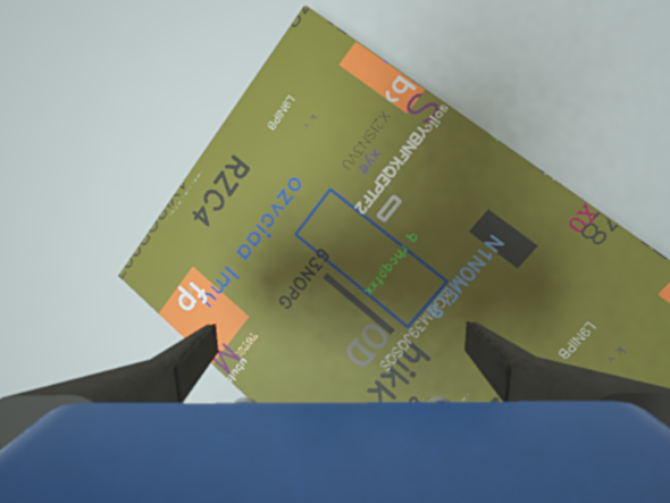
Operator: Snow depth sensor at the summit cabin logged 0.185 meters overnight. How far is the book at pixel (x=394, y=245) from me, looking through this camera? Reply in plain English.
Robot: Depth: 0.138 meters.
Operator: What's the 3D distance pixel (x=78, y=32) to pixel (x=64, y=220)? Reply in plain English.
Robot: Estimated: 0.104 meters.
